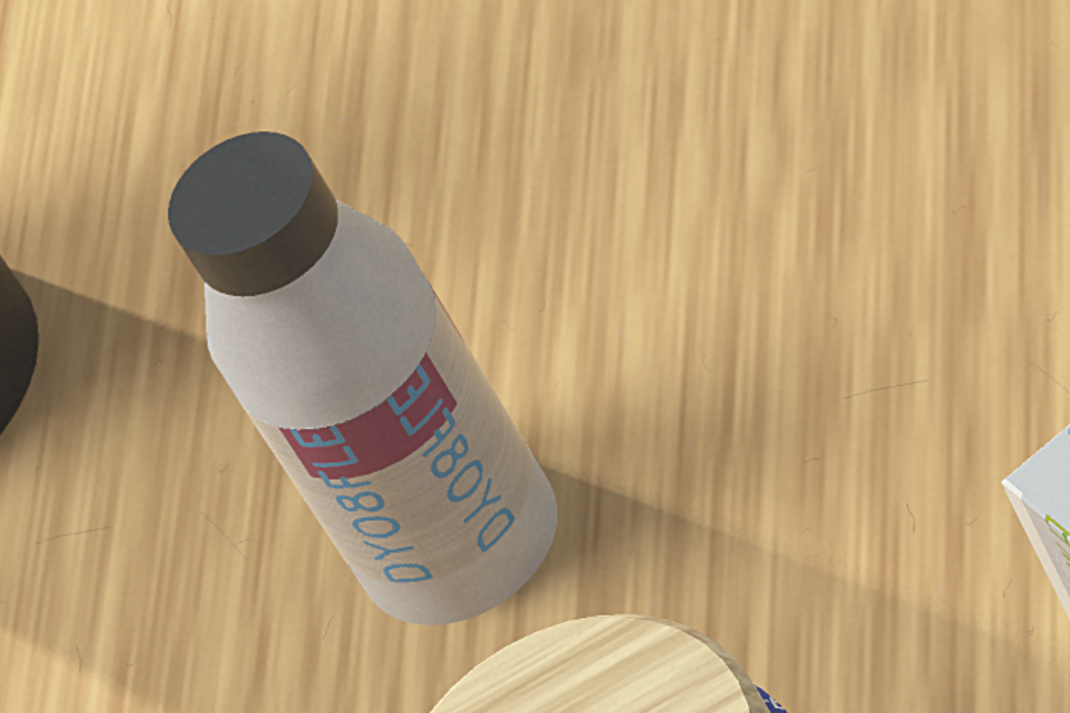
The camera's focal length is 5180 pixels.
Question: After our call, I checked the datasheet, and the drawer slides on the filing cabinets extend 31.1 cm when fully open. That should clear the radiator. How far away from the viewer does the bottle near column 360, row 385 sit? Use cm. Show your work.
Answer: Real size ≈ 4.3 cm
Opposite edges: (262, 435), (449, 316)
Size in pixels = √((449 − 262)² + (435 − 316)²) = 222 px
Depth = focal length × real size ÷ size in pixels = 5180 × 4.3 ÷ 222 = 100.3 cm
